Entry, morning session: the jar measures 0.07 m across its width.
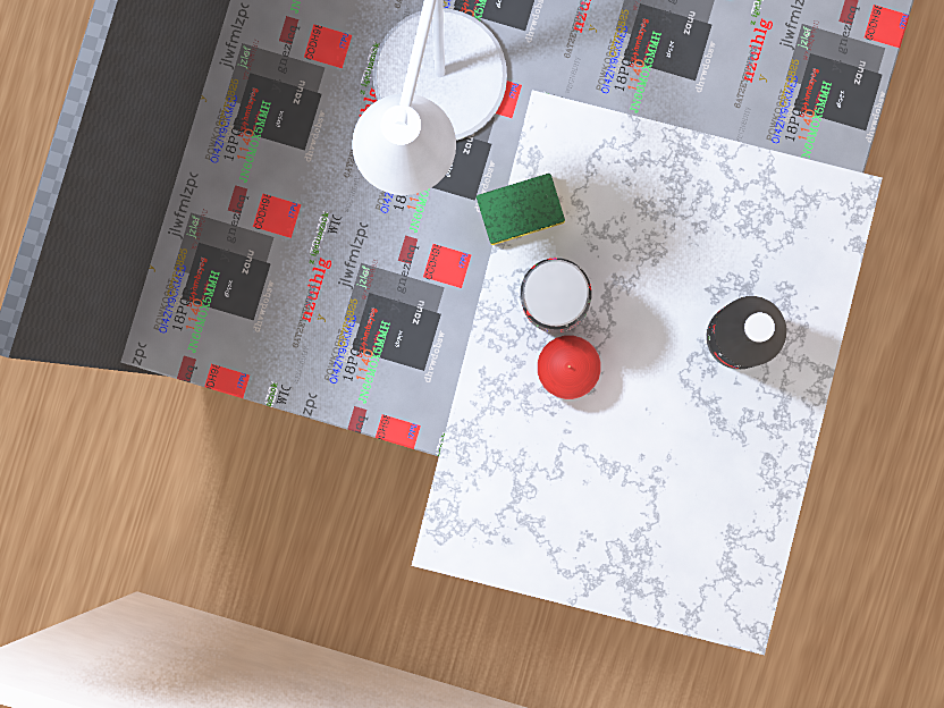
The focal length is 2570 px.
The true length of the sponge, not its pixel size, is 0.08 m.
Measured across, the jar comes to 0.07 m.
